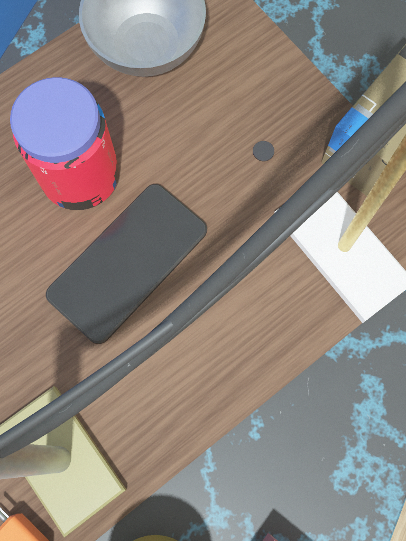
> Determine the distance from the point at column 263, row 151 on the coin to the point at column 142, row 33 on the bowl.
172mm.
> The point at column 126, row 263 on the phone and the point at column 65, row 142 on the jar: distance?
130mm.
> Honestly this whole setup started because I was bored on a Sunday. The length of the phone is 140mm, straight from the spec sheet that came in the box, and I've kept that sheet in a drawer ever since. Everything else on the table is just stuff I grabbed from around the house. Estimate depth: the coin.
608mm.
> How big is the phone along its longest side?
140mm.
